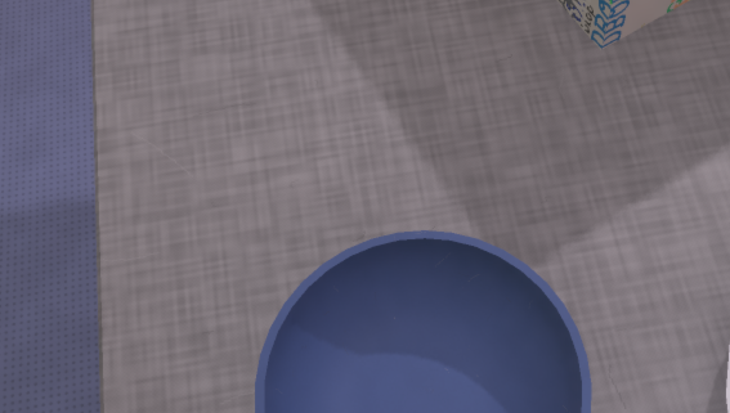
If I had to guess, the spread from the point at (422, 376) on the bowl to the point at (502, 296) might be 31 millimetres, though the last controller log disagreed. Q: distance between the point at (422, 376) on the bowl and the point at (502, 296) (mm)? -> 40 millimetres
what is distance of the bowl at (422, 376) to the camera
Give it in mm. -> 333 millimetres
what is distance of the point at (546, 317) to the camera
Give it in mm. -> 319 millimetres
